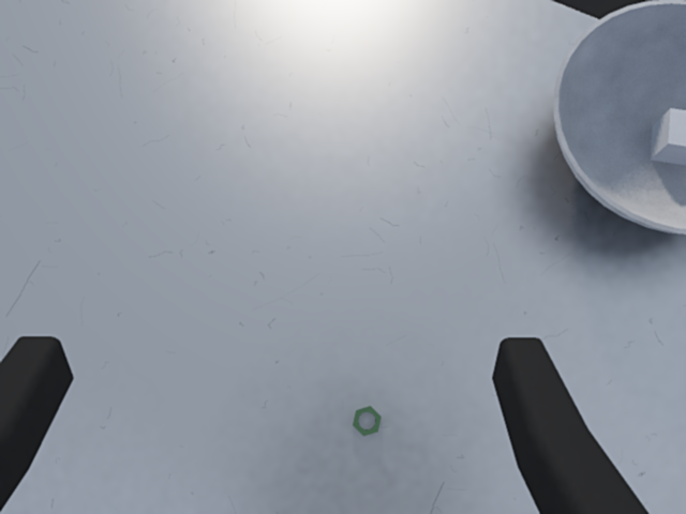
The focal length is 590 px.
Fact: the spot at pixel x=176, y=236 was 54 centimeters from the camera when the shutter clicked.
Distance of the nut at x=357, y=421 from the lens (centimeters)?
Approximately 48.1 centimeters.
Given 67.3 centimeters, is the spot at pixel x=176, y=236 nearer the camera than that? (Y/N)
Y.
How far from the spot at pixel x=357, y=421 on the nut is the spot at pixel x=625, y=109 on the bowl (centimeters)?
Approximately 37.3 centimeters.
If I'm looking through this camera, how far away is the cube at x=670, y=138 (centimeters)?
Approximately 50.4 centimeters.
